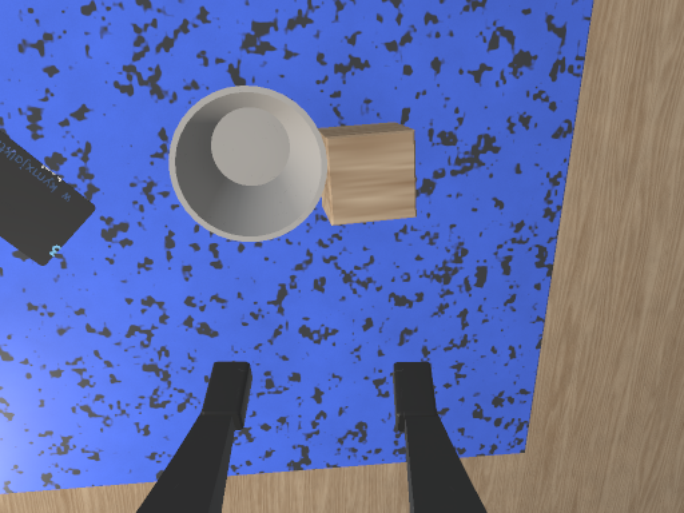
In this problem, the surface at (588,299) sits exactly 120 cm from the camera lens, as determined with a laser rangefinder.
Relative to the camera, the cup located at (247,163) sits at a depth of 34.4 cm.
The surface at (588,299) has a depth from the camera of 120 cm.
